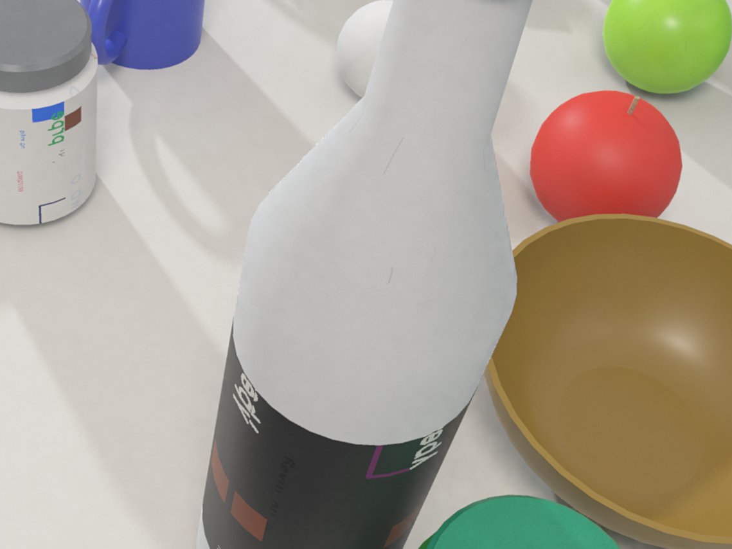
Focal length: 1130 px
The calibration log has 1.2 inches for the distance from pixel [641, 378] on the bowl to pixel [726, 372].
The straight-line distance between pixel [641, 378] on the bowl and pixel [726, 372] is 1.2 inches.
